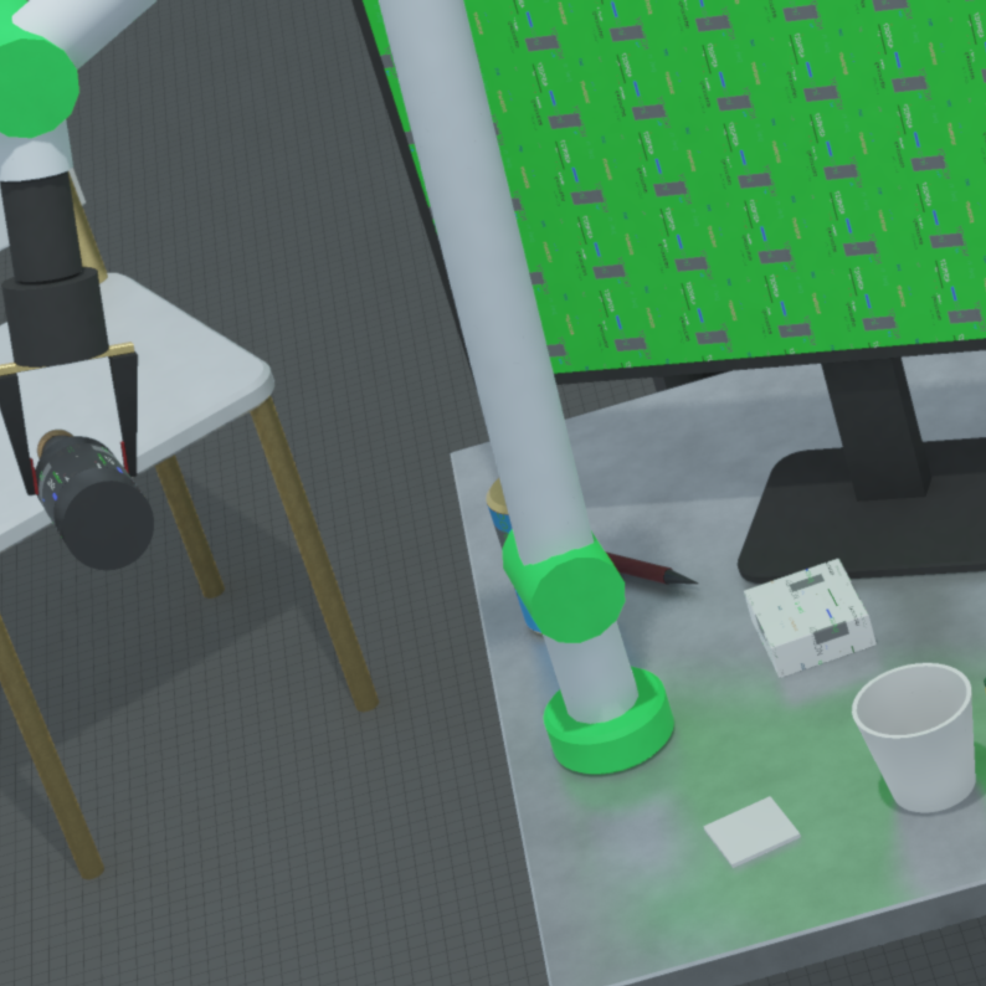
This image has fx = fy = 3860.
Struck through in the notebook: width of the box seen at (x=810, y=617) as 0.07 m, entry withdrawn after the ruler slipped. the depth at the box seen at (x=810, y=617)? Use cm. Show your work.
Physical size ≈ 7.8 cm
Edges: (759, 635), (859, 601)
Size in the image = √((859 − 759)² + (635 − 601)²) = 106 px
Distance = focal length × physical size ÷ size in the image = 3860 × 7.8 ÷ 106 = 284.0 cm
